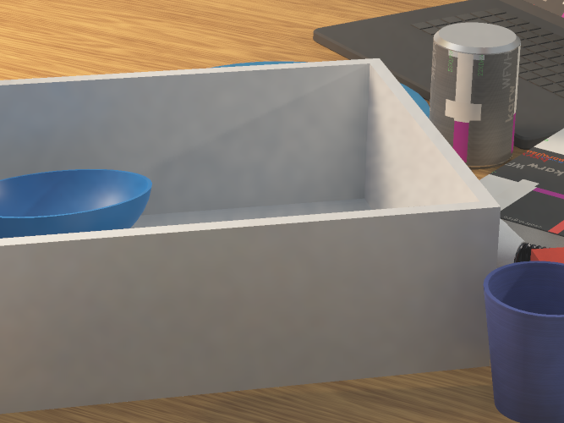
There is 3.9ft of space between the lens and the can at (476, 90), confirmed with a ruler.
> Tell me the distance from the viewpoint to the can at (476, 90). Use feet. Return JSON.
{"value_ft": 3.9}
